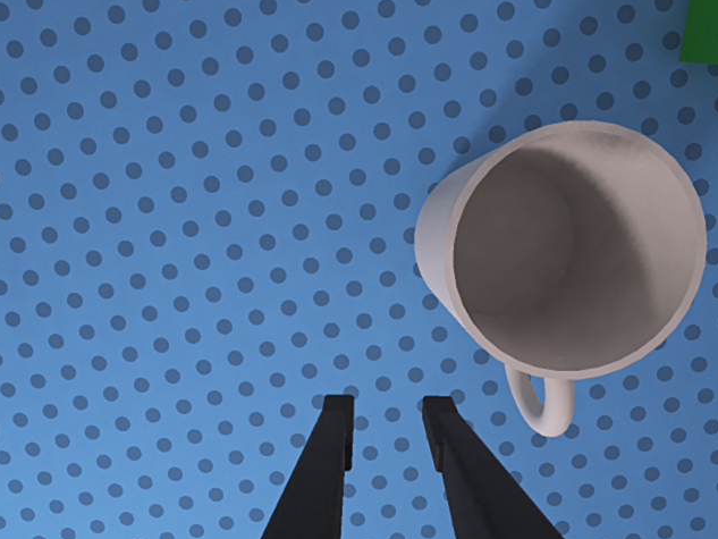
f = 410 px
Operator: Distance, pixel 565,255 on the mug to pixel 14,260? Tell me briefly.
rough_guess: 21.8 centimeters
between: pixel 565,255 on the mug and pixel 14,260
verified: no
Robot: Close to 29.1 centimeters.
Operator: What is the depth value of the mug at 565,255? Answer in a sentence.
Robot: The depth is 21.3 centimeters.
